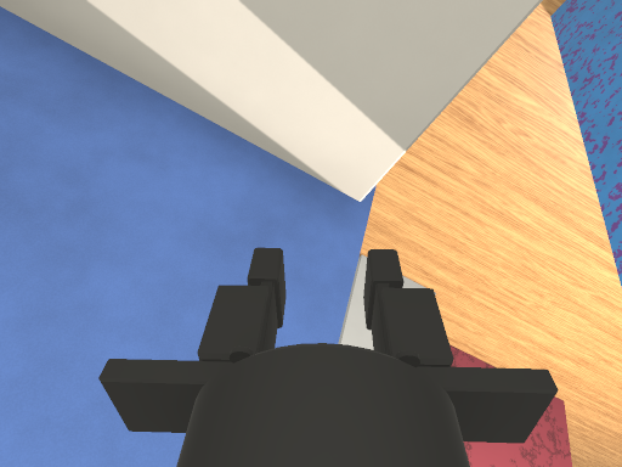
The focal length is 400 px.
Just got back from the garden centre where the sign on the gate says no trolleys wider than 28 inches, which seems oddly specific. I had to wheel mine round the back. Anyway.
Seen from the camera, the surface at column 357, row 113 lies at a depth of 9 inches.
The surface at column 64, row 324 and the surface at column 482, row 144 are 43 inches apart.
